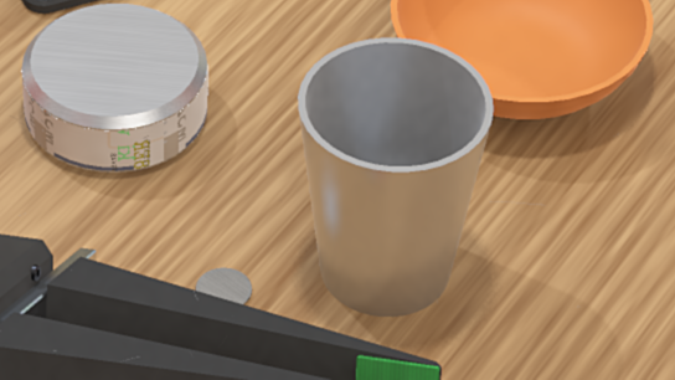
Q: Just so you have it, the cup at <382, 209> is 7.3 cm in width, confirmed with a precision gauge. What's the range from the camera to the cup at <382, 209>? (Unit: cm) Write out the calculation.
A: Actual span = 7.3 cm (as stated)
Edge pixels: (304, 153), (470, 198)
Span in the image = √((470 - 304)² + (198 - 153)²) = 172 px
Focal length ≈ 2710 px
Depth = focal length × actual span / span in the image = 2710 × 7.3 / 172 = 115.0 cm
